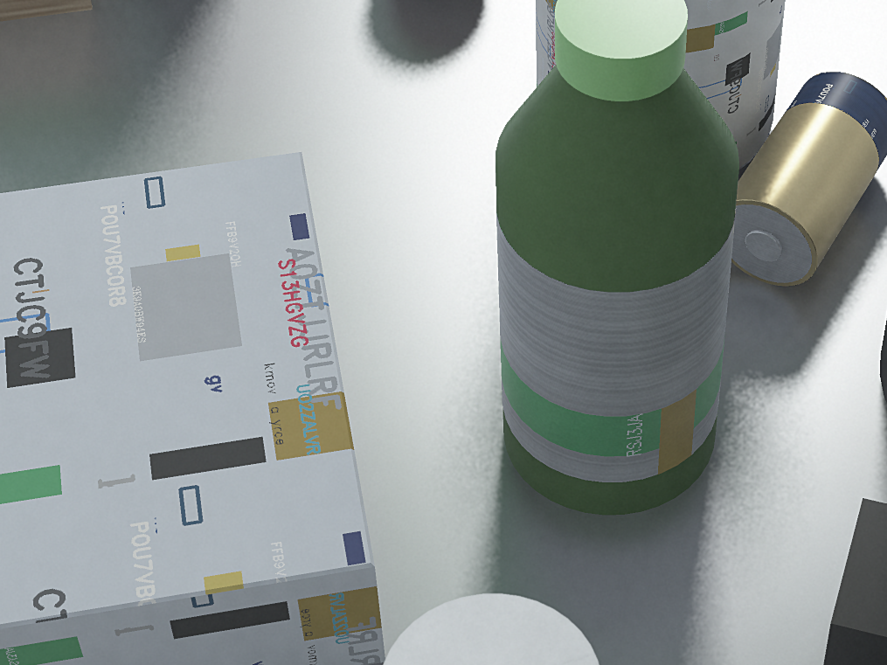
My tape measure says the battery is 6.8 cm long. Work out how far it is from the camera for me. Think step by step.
Physical span ≈ 6.8 cm (as stated)
Edges: (747, 273), (866, 81)
Span in pixels = √((866 - 747)² + (273 - 81)²) = 226 px
Focal length ≈ 2220 px
Distance from the camera = focal length · physical span / span in pixels = 2220 · 6.8 / 226 = 66.8 cm
